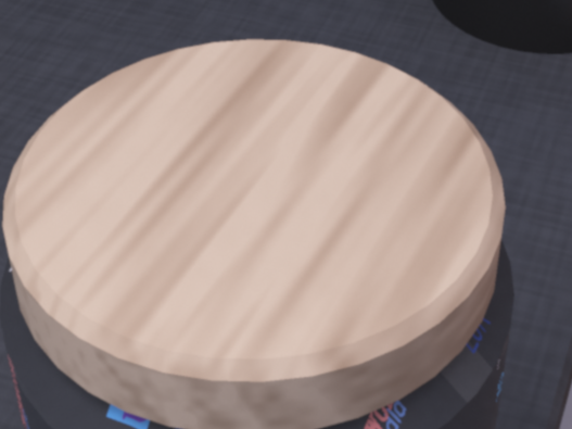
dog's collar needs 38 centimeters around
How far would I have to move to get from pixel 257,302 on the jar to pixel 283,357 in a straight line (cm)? 1
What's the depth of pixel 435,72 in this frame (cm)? 41
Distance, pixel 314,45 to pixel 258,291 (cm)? 5.7
